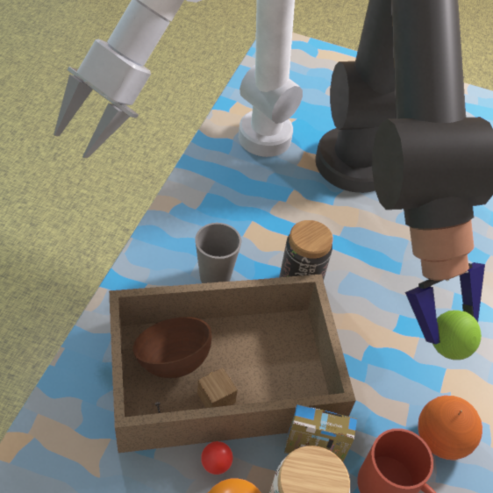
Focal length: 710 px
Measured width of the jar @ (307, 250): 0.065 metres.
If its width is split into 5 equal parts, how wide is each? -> 0.013 metres
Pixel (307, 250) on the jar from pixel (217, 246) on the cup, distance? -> 0.159 metres
